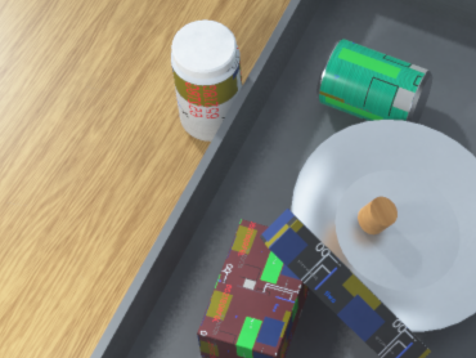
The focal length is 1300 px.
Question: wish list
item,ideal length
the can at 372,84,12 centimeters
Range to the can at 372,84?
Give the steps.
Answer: Physical size ~ 11.6 cm
Edges: (323, 68), (425, 105)
Apparent size = sqrt((425 - 323)**2 + (105 - 68)**2) = 109 px
Depth = focal length * physical size / apparent size = 1300 * 11.6 / 109 = 138.3 cm
